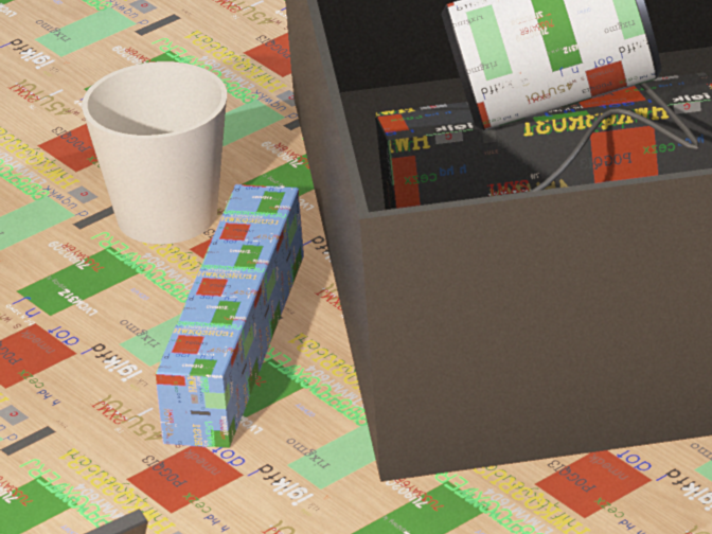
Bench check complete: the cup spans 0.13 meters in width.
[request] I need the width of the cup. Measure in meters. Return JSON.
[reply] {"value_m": 0.13}
